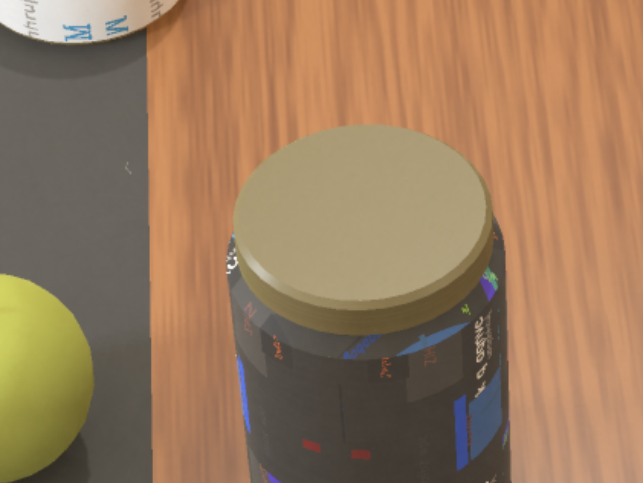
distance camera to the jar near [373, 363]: 100 centimeters.
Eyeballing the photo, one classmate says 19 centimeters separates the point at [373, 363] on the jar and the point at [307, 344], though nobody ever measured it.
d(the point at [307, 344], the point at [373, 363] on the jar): 2 centimeters.
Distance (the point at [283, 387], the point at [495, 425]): 8 centimeters.
